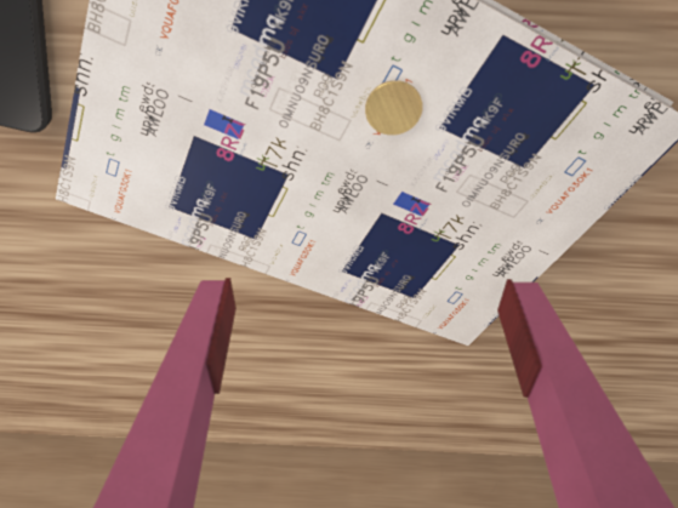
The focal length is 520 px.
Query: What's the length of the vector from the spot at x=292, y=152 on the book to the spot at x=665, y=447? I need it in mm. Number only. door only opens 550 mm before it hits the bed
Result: 401
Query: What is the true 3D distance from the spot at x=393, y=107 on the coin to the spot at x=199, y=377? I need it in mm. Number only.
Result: 137
